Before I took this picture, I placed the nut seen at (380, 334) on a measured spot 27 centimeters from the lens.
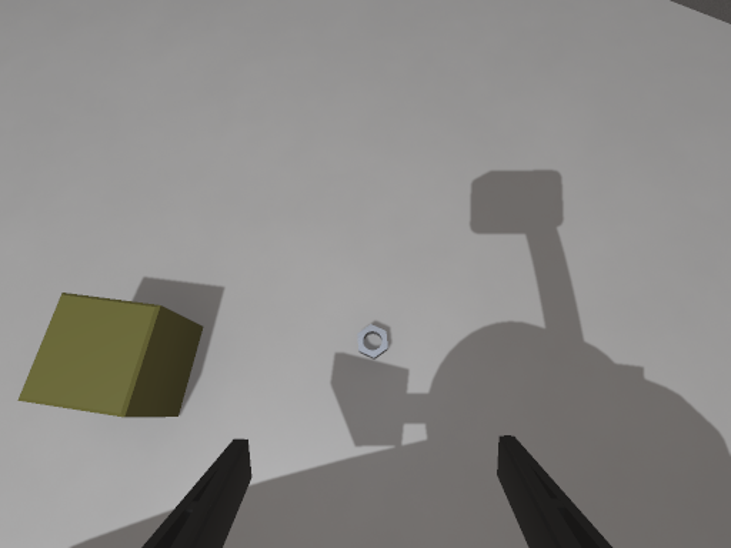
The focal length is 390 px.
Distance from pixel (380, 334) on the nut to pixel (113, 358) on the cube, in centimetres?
15.9 centimetres
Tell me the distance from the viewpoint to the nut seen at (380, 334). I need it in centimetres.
27 centimetres
